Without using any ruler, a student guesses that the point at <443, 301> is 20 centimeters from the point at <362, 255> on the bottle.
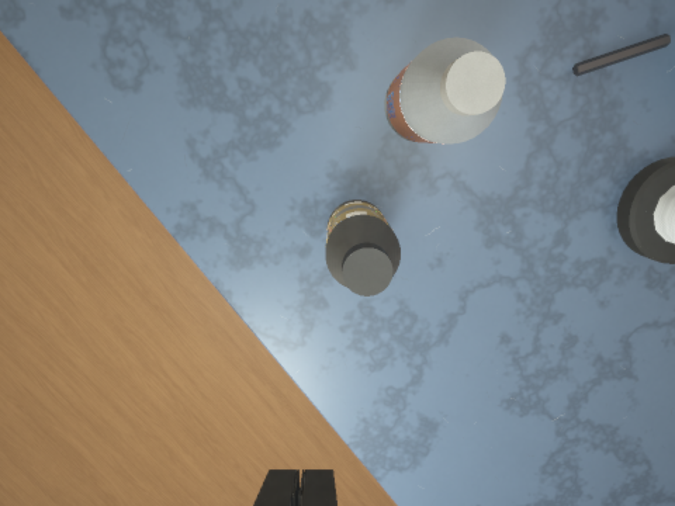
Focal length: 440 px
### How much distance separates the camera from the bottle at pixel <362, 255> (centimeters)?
25.6 centimeters or so.

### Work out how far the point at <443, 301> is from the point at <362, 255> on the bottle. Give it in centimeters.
Just about 17.2 centimeters.

